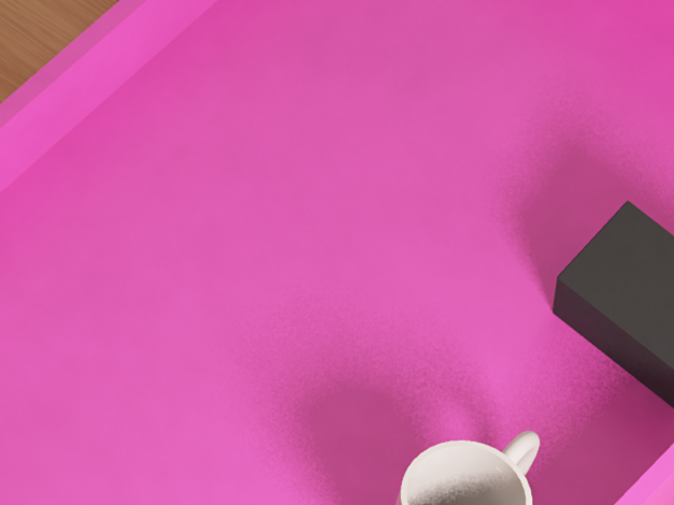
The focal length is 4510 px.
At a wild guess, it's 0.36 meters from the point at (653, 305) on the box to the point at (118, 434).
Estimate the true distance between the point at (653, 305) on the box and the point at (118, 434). Around 0.29 meters, point to point.
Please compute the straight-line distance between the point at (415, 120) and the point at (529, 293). roughly 0.12 meters
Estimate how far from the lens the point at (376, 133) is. Roughly 2.51 meters.
